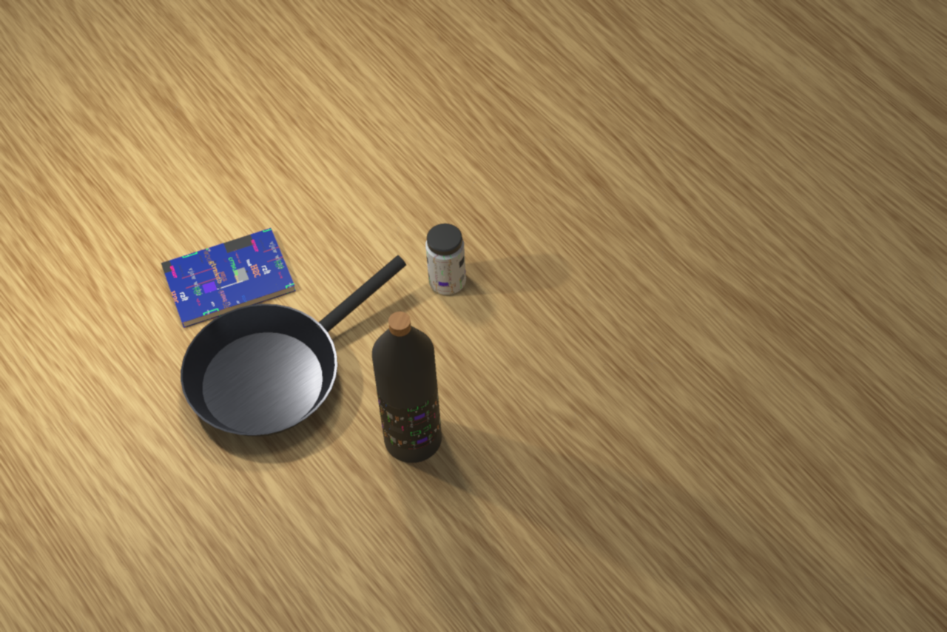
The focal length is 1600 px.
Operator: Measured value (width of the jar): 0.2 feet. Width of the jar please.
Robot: 0.2 feet
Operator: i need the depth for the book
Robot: 9 feet
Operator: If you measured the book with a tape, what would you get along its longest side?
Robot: 0.6 feet
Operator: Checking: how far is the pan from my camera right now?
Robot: 8.7 feet
